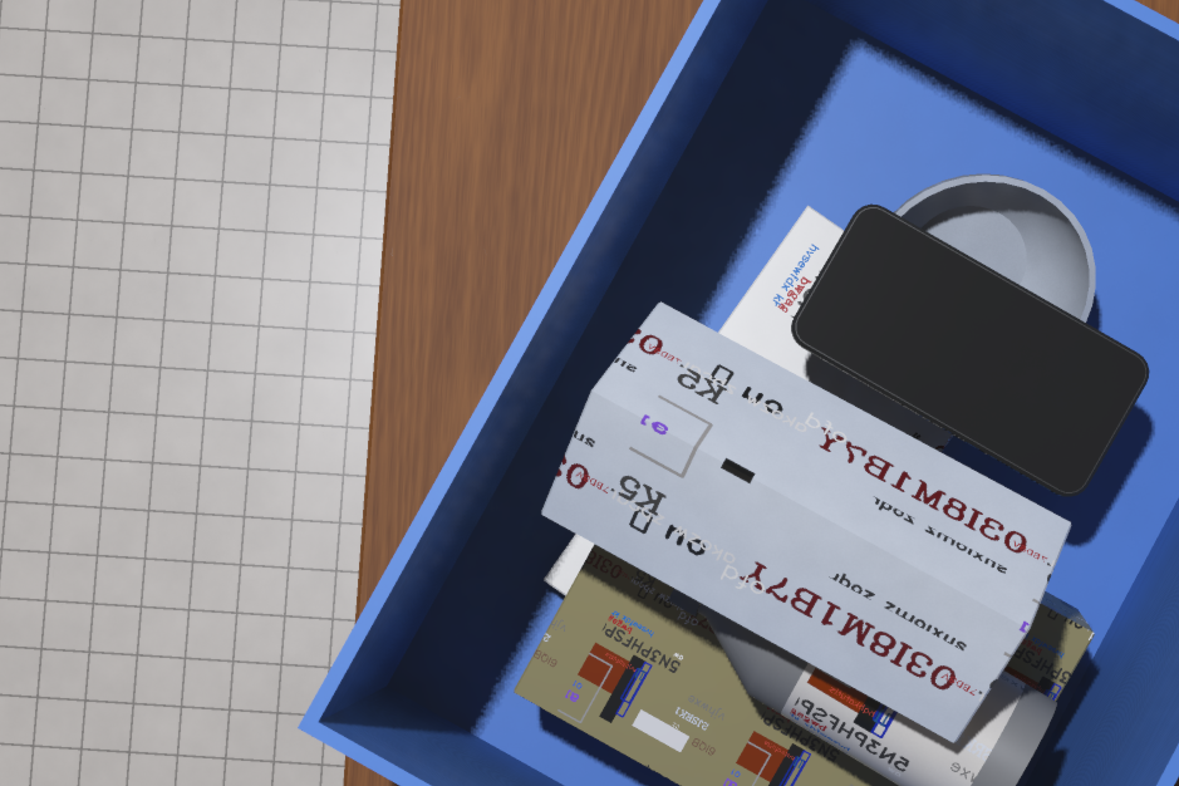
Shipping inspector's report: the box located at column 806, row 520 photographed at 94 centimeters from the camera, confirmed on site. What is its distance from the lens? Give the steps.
Distance ≈ 94.0 cm (as stated)
No estimate is needed, so the answer is 94.0 cm.
